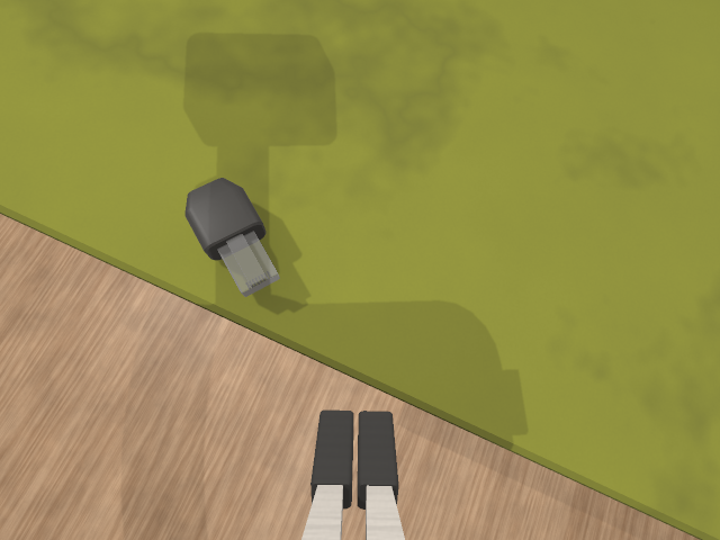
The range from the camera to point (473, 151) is 141 millimetres.
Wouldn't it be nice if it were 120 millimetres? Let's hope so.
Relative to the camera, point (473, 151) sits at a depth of 141 millimetres.
